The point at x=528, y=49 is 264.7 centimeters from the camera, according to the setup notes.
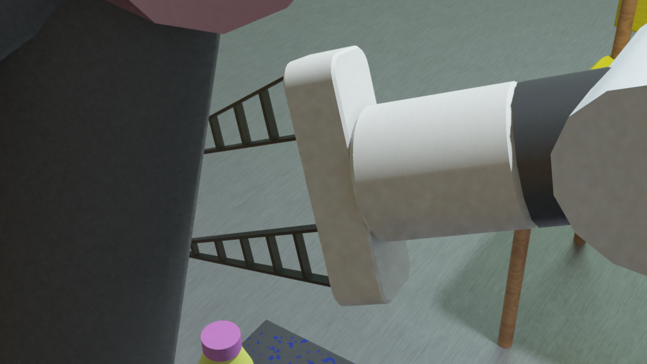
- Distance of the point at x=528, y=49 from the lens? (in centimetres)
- 264.7 cm
